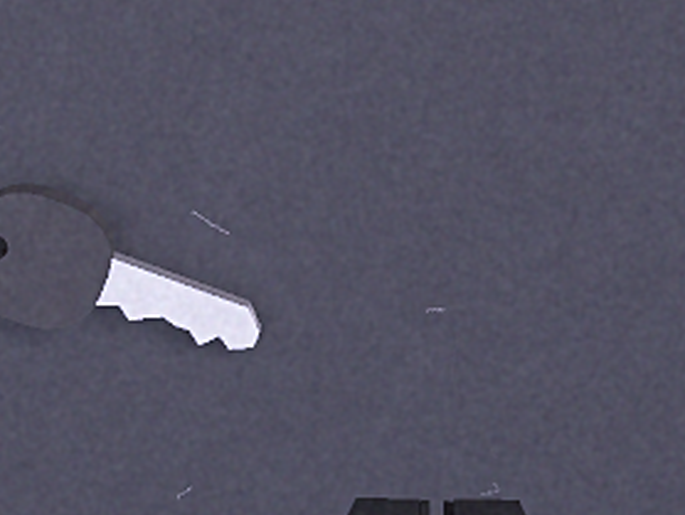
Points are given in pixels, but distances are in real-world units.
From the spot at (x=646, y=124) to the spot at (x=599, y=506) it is 6 centimetres.
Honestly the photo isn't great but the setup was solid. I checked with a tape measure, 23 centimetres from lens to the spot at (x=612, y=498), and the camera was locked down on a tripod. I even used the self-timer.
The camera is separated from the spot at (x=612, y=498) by 23 centimetres.
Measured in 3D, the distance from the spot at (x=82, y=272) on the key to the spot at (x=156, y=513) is 5 centimetres.
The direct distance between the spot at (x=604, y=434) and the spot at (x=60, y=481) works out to 9 centimetres.
